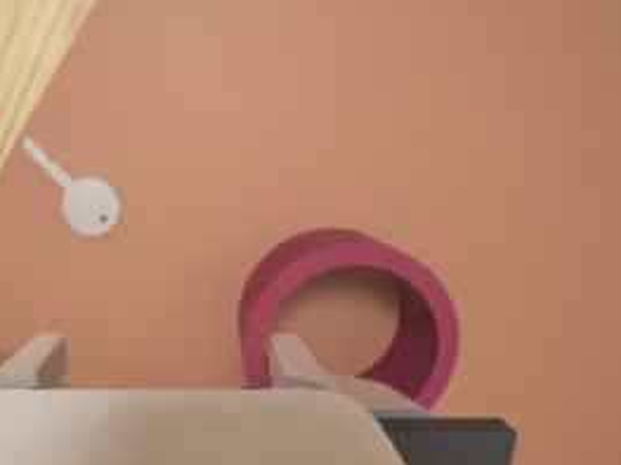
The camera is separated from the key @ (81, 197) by 22.9 centimetres.
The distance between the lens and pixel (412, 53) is 25.4 centimetres.
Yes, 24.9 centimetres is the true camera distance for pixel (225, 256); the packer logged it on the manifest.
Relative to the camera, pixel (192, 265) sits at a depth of 24.6 centimetres.
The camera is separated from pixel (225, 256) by 24.9 centimetres.
